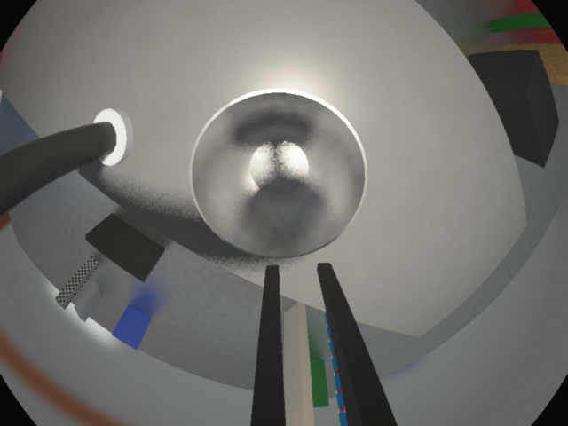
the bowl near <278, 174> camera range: 25.5 cm.
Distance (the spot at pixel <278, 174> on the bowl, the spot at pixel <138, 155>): 21.4 cm.
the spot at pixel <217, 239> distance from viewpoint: 30.6 cm.
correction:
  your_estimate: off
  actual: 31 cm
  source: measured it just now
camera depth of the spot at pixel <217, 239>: 31 cm.
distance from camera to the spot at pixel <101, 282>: 168.2 cm.
